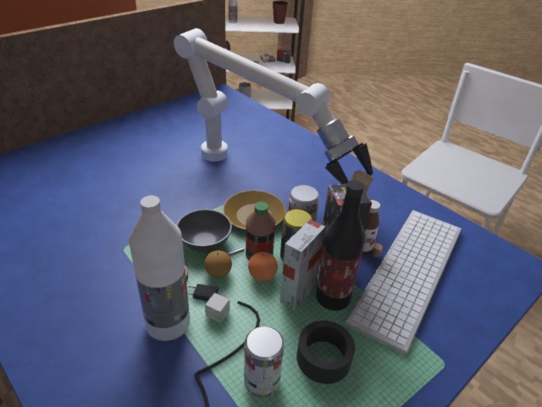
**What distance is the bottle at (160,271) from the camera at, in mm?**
773

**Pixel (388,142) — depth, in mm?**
3122

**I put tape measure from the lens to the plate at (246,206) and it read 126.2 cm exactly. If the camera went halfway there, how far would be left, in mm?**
631

